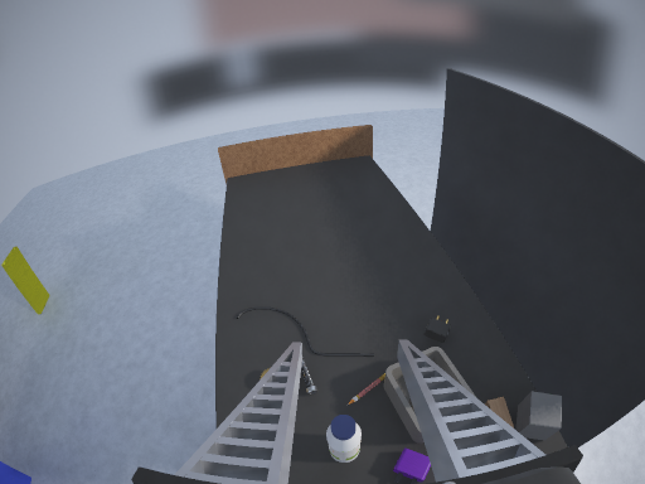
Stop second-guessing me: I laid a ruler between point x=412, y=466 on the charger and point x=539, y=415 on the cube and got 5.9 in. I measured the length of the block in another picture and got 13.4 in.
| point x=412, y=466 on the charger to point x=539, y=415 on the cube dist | 5.9 in |
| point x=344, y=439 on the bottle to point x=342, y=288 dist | 10.7 in |
